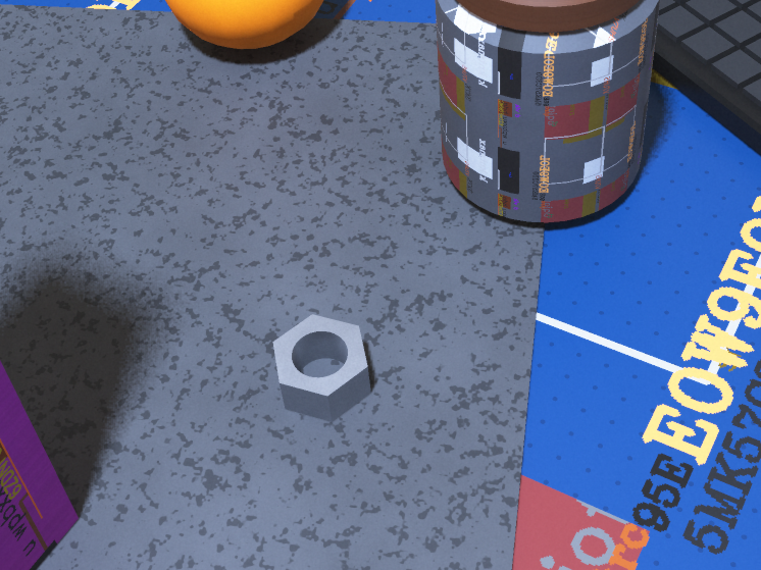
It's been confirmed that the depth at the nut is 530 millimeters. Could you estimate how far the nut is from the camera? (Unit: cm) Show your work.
Depth ≈ 53.0 cm (from the question)
Answer: 53.0 cm
